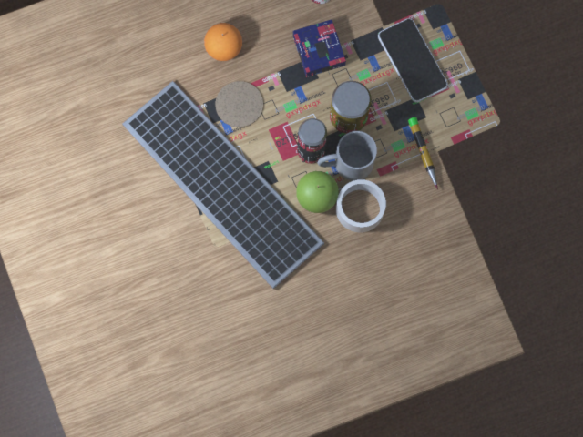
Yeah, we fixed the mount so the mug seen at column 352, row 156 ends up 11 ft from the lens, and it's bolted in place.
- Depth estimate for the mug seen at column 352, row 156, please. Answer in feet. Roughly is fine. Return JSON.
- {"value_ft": 11}
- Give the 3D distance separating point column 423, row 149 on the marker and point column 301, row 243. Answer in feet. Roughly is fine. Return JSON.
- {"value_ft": 1}
